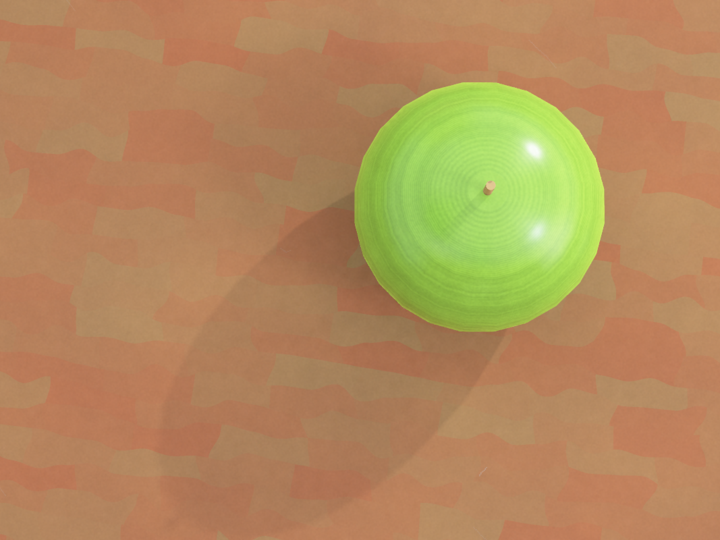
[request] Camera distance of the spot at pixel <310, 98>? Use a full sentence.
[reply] The distance from the camera to the spot at pixel <310, 98> is 447 mm.
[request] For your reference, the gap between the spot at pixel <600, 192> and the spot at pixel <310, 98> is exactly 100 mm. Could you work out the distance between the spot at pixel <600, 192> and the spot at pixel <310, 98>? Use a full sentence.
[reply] The distance from the spot at pixel <600, 192> to the spot at pixel <310, 98> is 100 mm.
